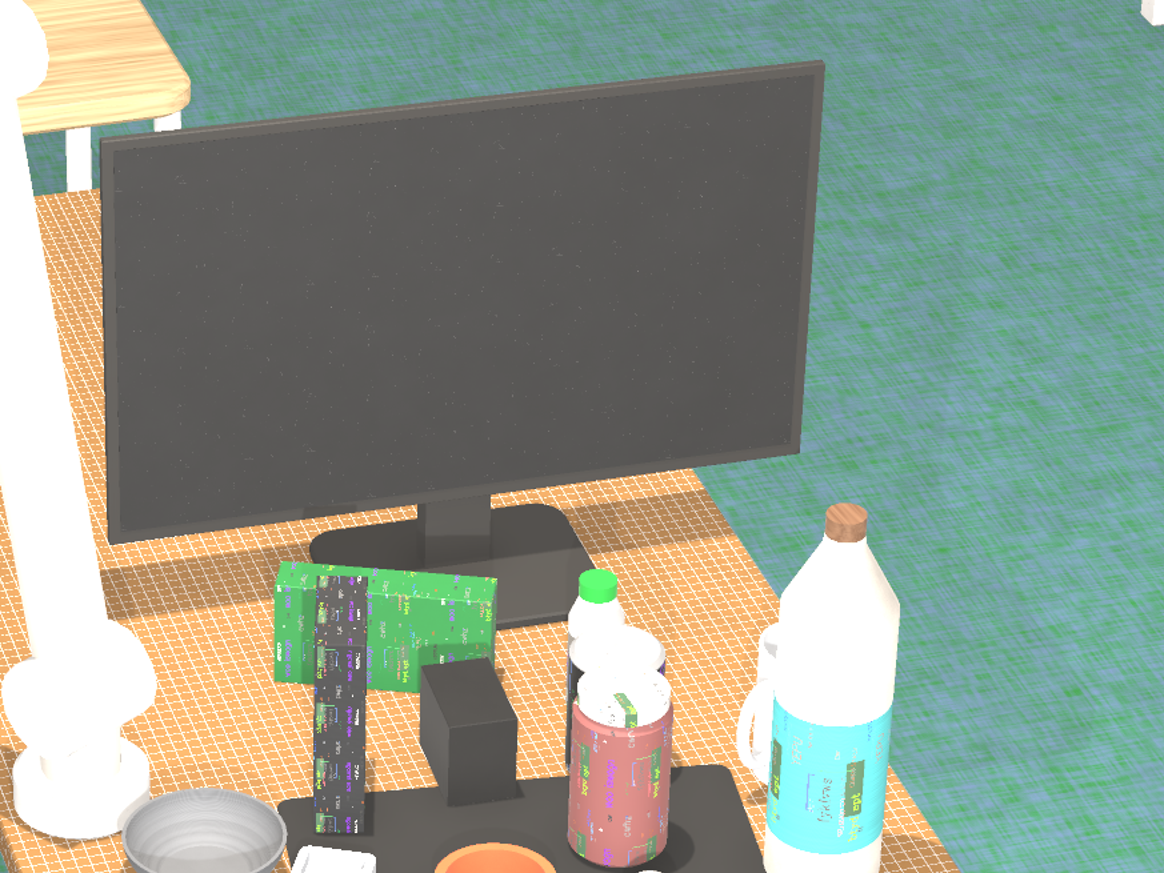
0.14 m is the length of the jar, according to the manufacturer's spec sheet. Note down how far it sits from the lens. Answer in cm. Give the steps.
Actual size ~ 14.0 cm (as stated)
Edges: (616, 867), (624, 663)
Size in the image = sqrt((624 - 616)**2 + (867 - 663)**2) = 204 px
Focal length ~ 4880 px
Distance = focal length * actual size / size in the image = 4880 * 14.0 / 204 = 334.9 cm
